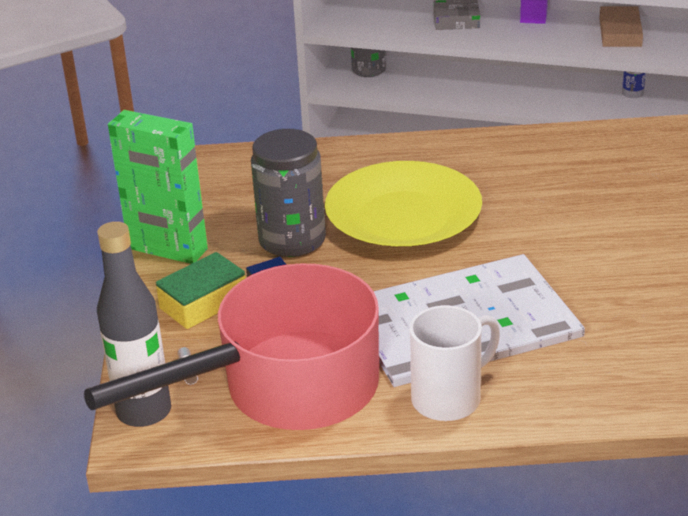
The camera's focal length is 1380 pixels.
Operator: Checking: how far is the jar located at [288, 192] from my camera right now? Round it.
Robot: roughly 5 feet
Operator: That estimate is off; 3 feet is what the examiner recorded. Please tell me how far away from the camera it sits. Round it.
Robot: 3 feet
